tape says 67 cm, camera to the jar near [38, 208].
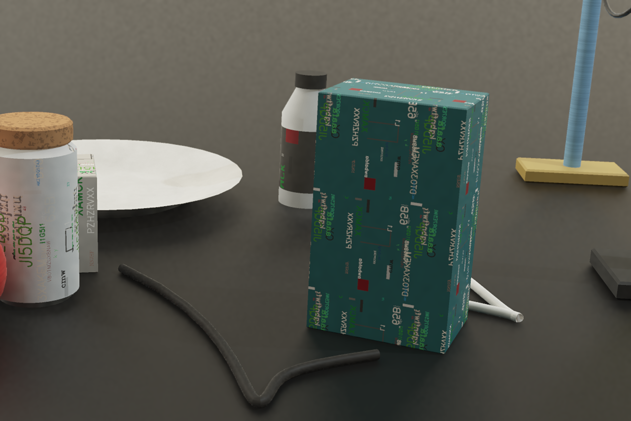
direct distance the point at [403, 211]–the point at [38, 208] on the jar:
24 cm
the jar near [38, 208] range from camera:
67 cm
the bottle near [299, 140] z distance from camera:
93 cm
